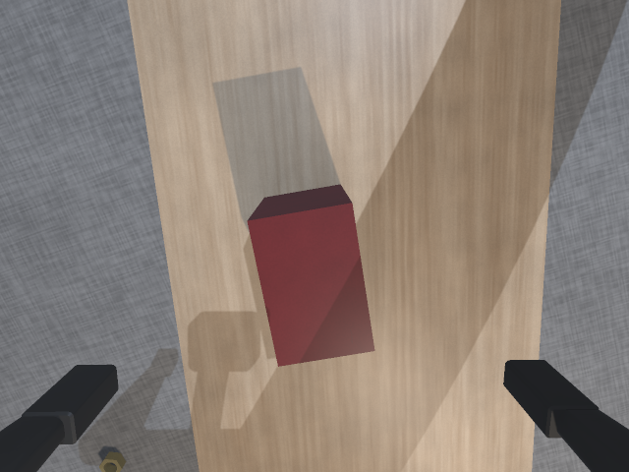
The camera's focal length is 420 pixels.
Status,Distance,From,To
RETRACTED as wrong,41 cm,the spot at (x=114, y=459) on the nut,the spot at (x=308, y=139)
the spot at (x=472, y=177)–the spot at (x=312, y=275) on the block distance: 11.9 cm
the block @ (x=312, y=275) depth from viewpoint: 17.9 cm
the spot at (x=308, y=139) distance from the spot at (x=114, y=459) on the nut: 23.7 cm
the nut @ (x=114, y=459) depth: 27.2 cm
